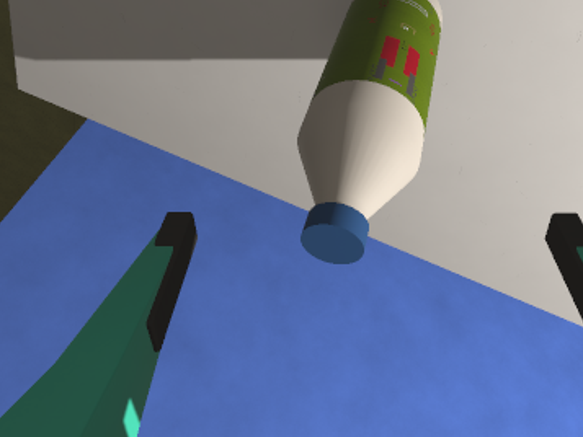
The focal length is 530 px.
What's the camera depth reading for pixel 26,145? The z-distance from the camera to pixel 26,145 is 77.9 inches.
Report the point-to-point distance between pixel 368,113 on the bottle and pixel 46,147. Straight-line distance, pixel 368,113 on the bottle to pixel 46,147: 76 inches.
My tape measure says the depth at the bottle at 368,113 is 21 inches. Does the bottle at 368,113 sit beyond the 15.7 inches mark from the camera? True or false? true
